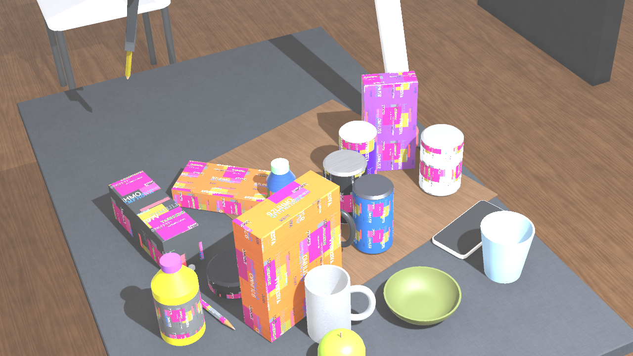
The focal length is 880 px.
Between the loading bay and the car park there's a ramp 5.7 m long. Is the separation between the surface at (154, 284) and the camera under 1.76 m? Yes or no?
yes
